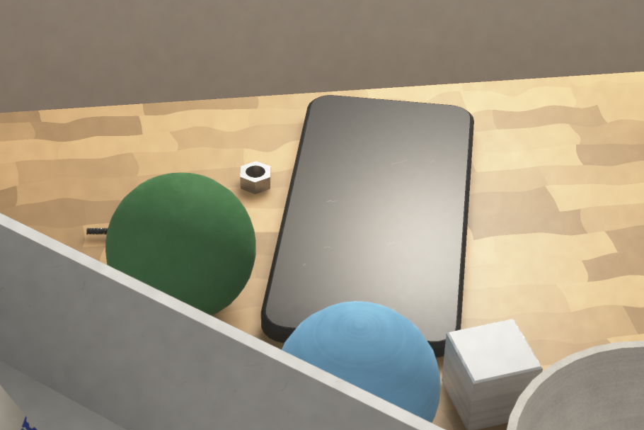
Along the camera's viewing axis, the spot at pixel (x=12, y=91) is 960 millimetres out.
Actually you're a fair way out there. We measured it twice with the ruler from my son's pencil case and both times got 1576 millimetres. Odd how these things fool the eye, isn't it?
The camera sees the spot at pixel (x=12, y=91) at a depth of 1576 millimetres.
